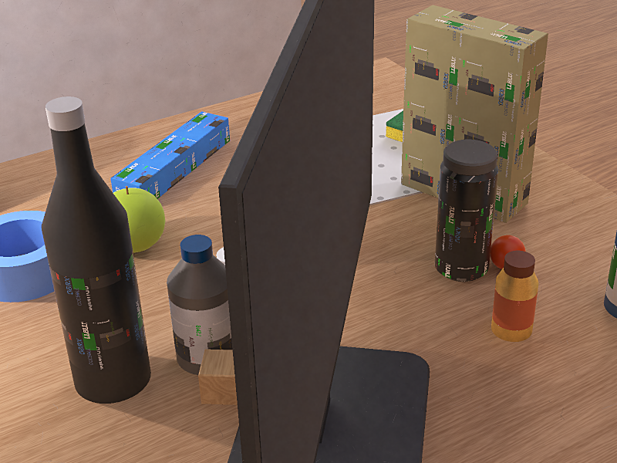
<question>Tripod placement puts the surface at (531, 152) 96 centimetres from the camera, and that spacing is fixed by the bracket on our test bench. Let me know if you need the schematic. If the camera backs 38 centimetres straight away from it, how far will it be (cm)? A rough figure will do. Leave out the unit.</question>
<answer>134</answer>
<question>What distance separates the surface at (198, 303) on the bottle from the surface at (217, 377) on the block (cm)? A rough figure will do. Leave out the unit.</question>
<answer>6</answer>
